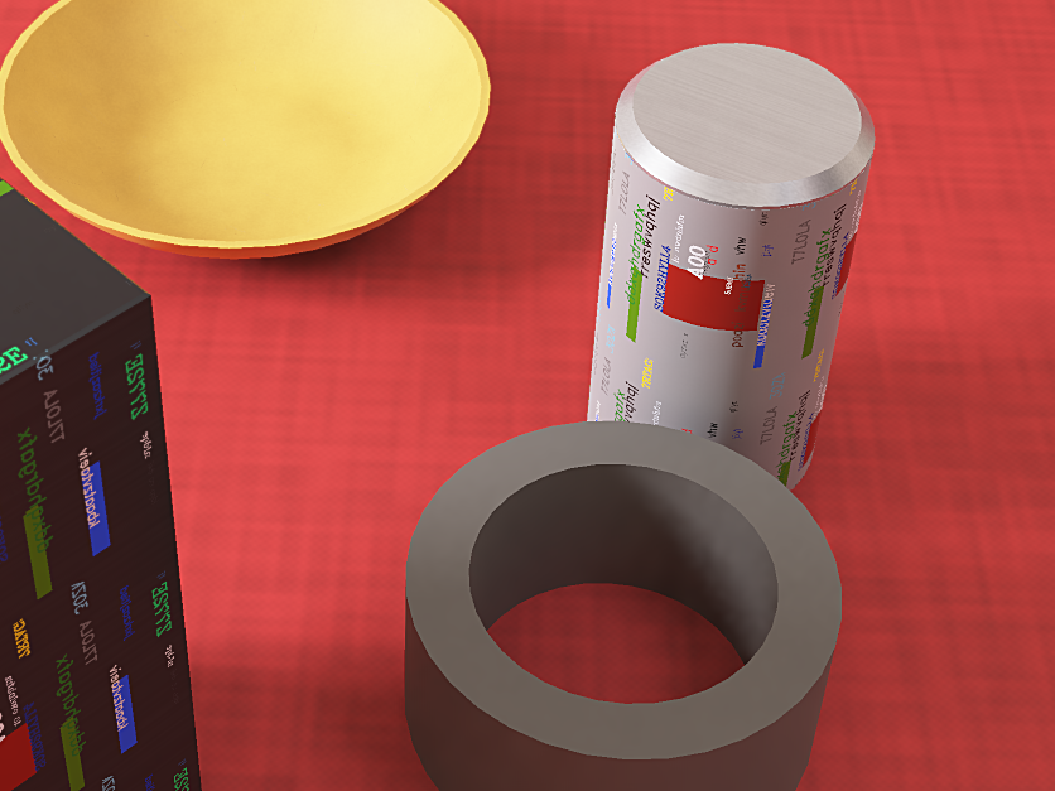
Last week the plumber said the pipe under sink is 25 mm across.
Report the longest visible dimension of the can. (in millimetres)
About 105 mm.
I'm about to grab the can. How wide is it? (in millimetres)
Around 64 mm, I'd say.
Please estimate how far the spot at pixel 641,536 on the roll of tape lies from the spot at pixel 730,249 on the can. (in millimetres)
That's roughly 88 mm.
